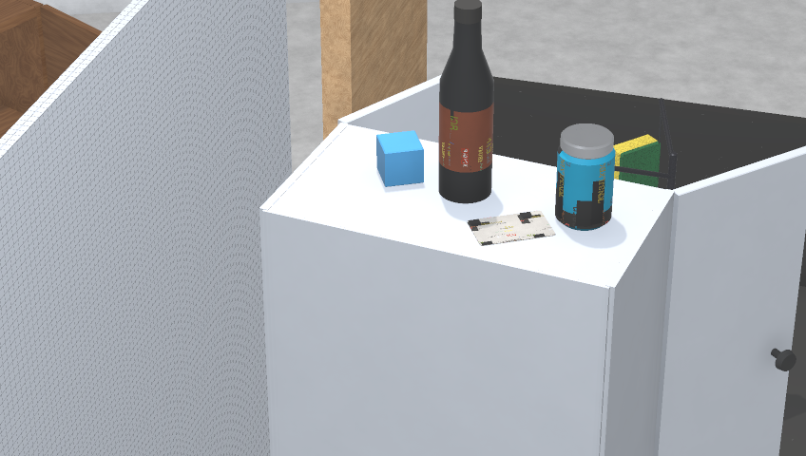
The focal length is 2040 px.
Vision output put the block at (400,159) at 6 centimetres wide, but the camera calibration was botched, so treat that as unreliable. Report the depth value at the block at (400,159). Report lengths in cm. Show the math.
Real size ≈ 5.3 cm
Edges: (377, 161), (423, 156)
Apparent size = sqrt((423 - 377)^2 + (161 - 156)^2) = 46 px
Distance = focal length * real size / apparent size = 2040 * 5.3 / 46 = 235.0 cm
